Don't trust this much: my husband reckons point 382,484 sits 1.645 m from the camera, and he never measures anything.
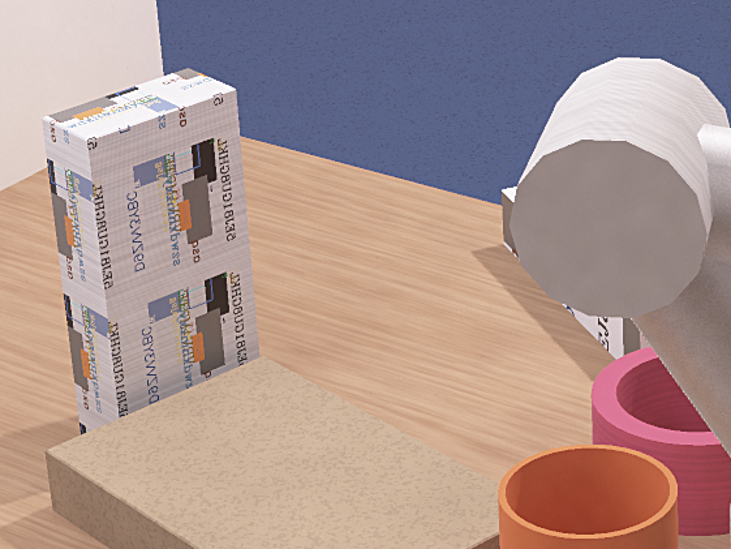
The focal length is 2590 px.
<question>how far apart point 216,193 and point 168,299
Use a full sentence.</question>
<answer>Going straight from point 216,193 to point 168,299 covers 0.056 m.</answer>
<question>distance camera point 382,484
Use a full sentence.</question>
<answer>The camera sees point 382,484 at a depth of 1.176 m.</answer>
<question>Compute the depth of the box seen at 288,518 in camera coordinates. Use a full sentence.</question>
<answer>The distance from the camera to the box seen at 288,518 is 1.156 m.</answer>
